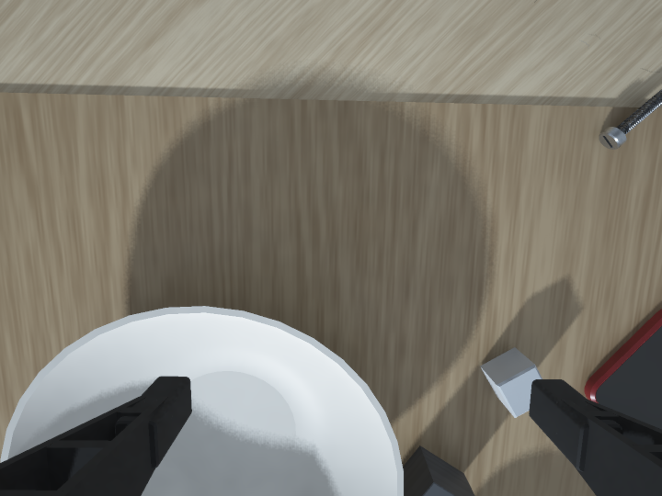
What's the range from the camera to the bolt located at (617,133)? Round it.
About 19 cm
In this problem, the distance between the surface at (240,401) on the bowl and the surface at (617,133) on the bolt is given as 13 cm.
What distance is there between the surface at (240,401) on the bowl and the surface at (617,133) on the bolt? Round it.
13 cm
